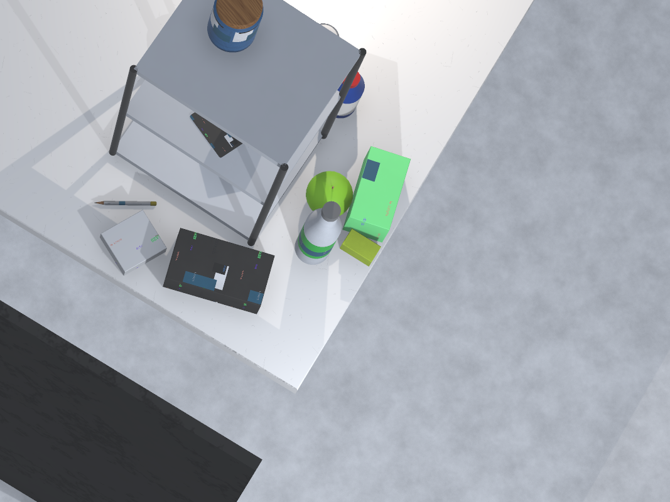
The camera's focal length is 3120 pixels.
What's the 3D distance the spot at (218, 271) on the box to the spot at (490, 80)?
4 feet
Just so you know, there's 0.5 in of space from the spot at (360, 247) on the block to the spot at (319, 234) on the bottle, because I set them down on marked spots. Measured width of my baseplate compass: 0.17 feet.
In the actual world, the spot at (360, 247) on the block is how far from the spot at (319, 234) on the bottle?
Roughly 0.5 feet. The 0.5 in figure must have the wrong number or unit.
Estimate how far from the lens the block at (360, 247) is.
17.1 feet
